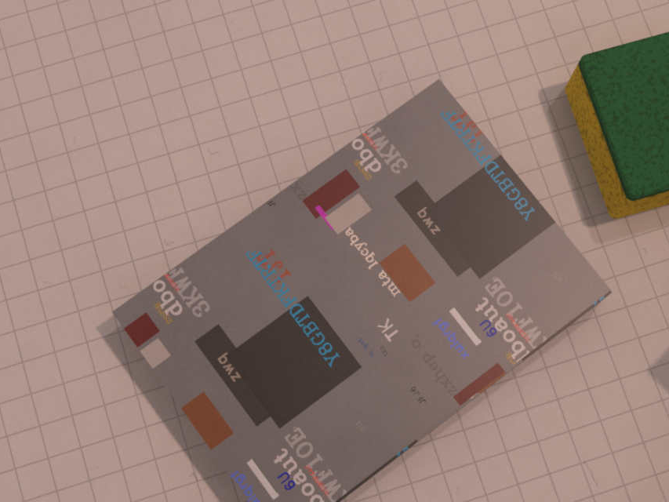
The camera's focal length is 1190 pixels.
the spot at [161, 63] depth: 566 millimeters
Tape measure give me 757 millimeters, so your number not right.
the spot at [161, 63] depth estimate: 757 millimeters
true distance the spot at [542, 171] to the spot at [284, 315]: 189 millimeters
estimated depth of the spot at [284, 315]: 689 millimeters
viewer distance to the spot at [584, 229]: 735 millimeters
